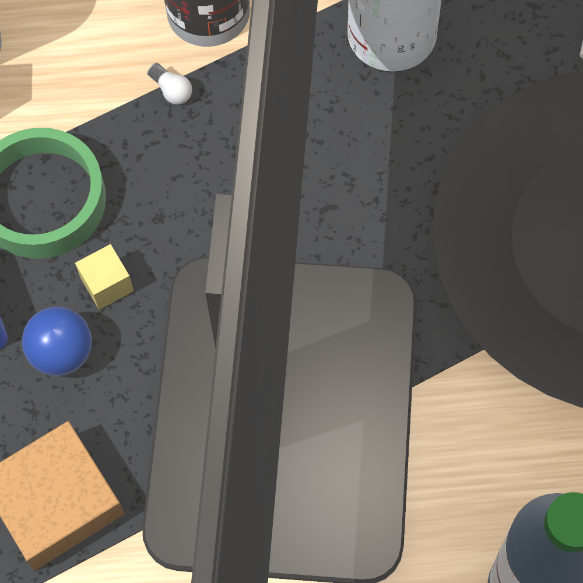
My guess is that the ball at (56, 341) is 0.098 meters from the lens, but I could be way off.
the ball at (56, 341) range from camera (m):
1.013
